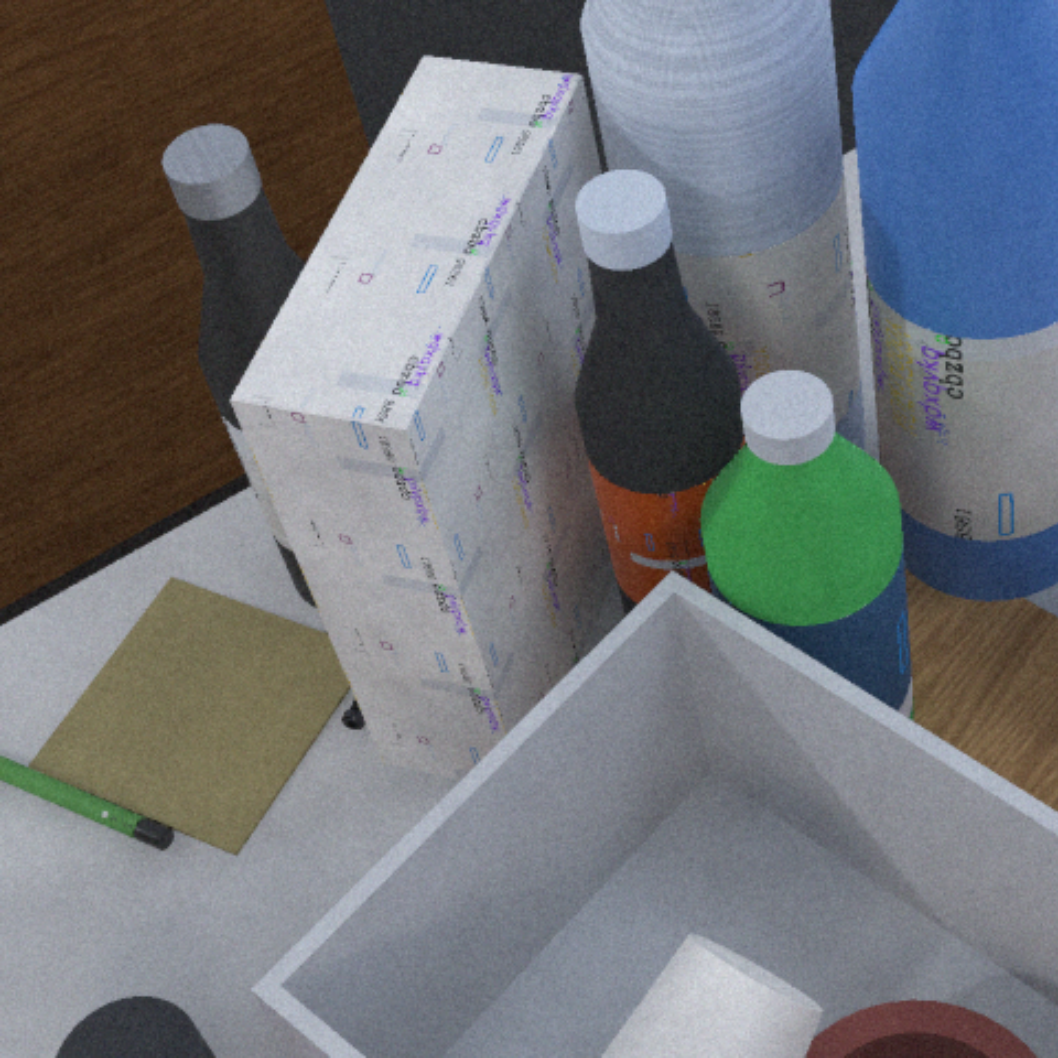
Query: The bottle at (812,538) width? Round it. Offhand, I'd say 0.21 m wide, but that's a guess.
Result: Around 0.07 m, I'd say.
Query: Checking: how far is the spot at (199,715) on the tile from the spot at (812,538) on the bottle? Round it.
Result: It's about 0.3 m.
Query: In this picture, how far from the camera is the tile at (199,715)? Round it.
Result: It's about 0.9 m away.
